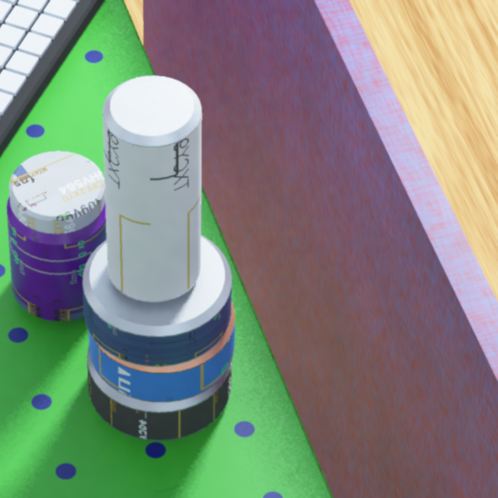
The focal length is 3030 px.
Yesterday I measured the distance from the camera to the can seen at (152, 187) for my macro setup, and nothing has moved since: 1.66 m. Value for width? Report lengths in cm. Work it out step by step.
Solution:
Depth = 166.0 cm (given)
Opposite edges: (105, 189), (200, 189)
Size in pixels = 200 - 105 = 95 px
Physical size = depth * size in pixels / focal length = 166.0 * 95 / 3030 = 5.2 cm
